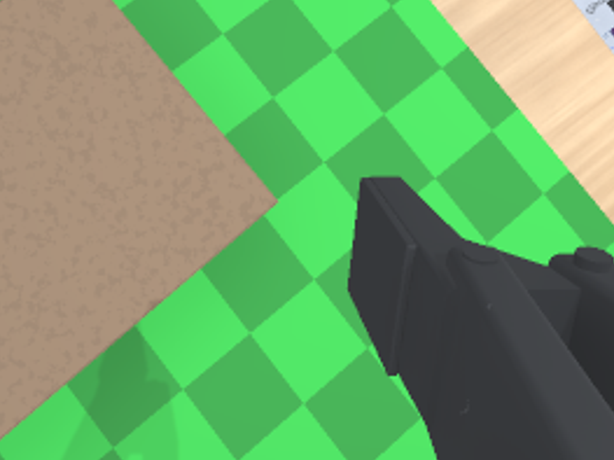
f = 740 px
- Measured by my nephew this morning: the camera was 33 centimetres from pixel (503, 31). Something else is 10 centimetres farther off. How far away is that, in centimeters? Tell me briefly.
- It works out to 43 centimetres.
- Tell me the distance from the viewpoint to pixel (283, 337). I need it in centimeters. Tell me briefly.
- The camera is 29.4 centimetres from pixel (283, 337).
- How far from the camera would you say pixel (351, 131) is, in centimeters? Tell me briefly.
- That's 30.6 centimetres.
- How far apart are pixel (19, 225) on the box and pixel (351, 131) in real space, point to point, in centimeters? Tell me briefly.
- I get 13.9 centimetres.
